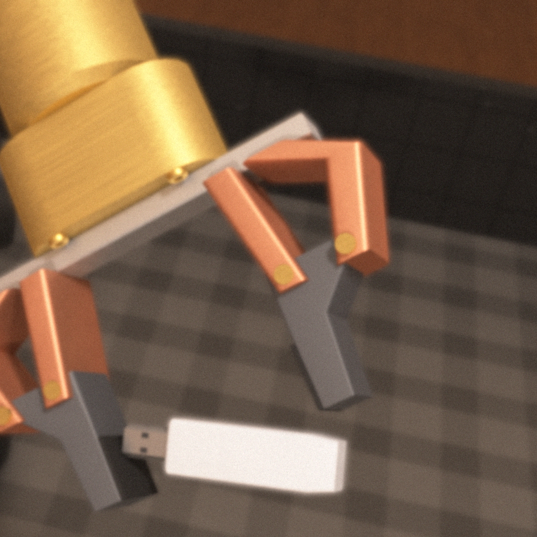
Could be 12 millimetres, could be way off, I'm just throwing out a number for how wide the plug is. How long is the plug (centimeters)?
Approx. 5.3 cm.
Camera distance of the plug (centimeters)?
Approx. 24.3 cm.
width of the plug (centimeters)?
Approx. 1.3 cm.
